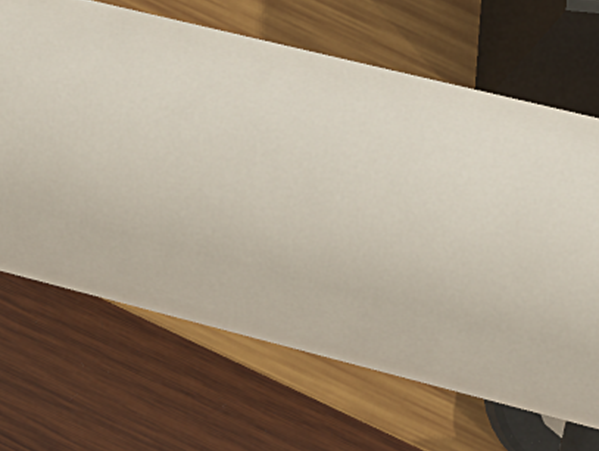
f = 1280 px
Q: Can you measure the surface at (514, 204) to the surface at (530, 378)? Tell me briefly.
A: About 3.5 cm, straight-line.
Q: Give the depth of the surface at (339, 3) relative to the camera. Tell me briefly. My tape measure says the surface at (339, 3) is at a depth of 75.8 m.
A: 75.8 m can't be right. It looks like about 75.8 cm.
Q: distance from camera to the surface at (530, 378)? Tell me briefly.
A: About 24.7 cm from the camera.
